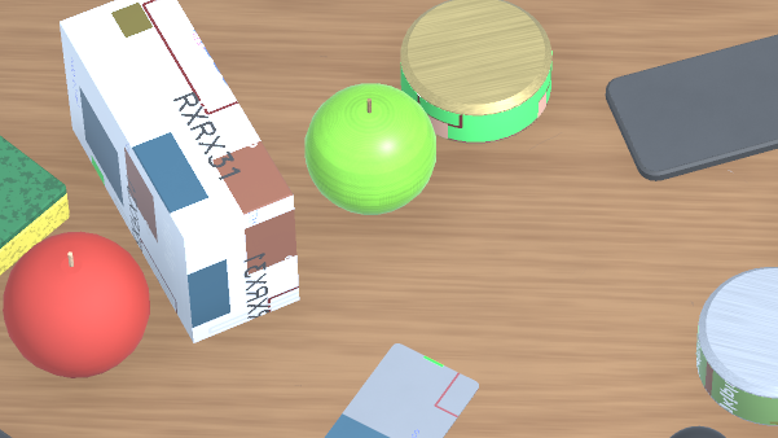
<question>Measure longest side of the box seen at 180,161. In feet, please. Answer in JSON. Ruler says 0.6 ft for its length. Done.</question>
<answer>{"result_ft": 0.6}</answer>
